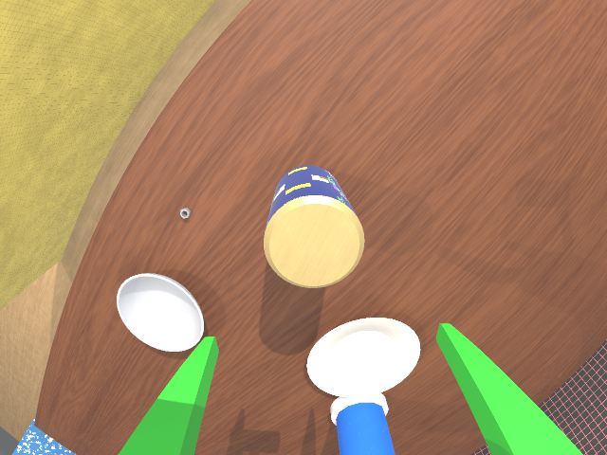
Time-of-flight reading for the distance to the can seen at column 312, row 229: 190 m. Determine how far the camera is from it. Roughly 193 mm. The 190 m figure must have the wrong number or unit.
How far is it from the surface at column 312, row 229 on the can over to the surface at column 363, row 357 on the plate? 271 mm.
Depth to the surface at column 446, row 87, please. 272 mm.
